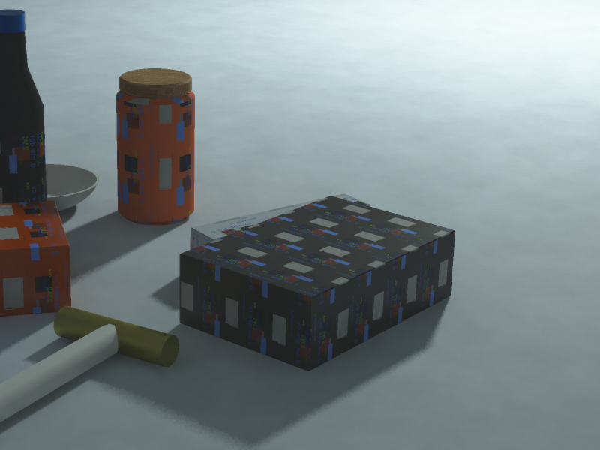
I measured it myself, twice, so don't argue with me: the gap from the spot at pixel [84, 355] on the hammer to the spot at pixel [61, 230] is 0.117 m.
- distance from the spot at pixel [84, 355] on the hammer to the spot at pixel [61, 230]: 0.117 m
